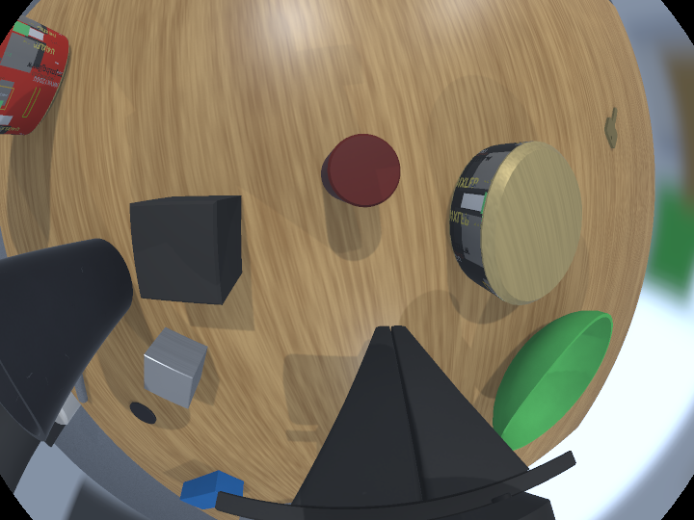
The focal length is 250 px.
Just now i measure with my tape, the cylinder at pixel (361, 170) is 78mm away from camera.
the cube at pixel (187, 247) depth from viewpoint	72mm
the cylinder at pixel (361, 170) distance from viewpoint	78mm
